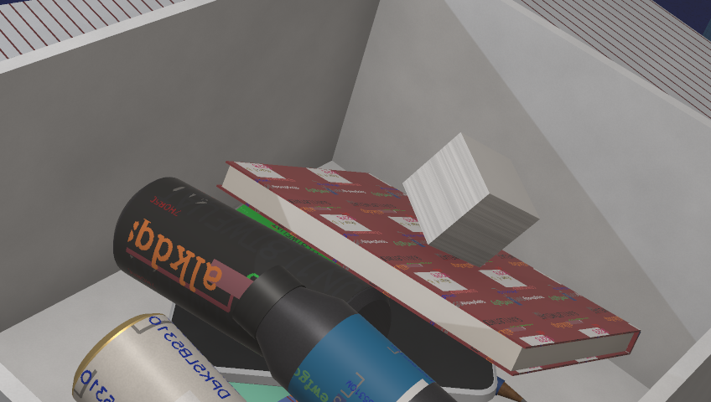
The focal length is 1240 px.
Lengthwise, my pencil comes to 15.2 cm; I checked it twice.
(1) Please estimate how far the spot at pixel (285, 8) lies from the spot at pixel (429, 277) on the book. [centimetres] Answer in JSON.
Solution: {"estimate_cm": 20.3}
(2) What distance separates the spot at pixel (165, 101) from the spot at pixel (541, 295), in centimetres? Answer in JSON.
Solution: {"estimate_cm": 21.4}
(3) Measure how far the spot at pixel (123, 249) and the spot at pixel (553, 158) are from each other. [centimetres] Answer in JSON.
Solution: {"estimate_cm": 26.1}
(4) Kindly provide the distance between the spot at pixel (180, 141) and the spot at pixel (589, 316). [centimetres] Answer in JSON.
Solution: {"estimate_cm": 23.7}
